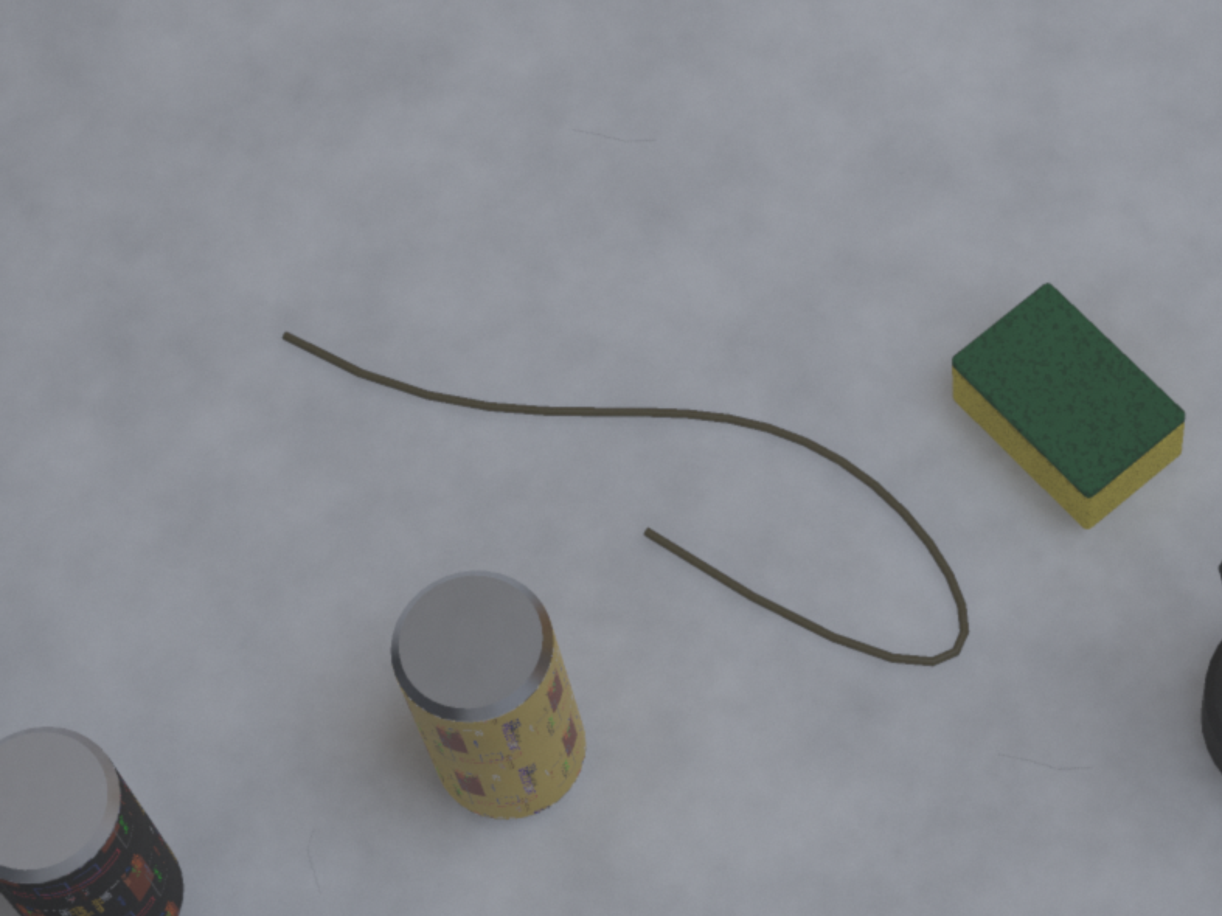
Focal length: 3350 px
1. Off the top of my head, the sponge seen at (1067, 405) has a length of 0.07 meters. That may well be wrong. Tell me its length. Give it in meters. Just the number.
0.1
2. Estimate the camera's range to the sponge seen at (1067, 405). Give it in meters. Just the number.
1.46
